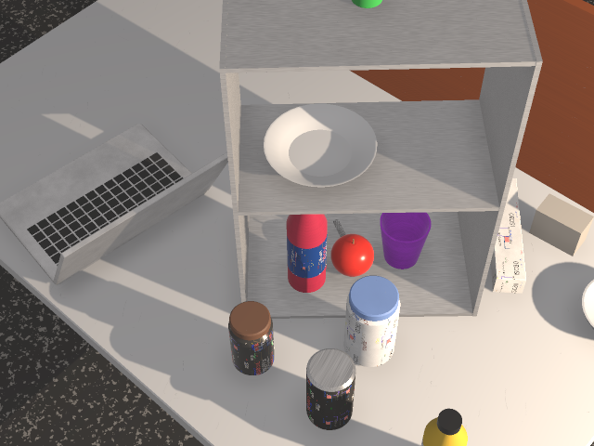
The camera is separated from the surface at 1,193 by 64.3 inches.
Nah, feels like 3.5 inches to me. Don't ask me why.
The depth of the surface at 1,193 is 64.3 inches.
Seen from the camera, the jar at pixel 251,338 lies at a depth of 52.3 inches.
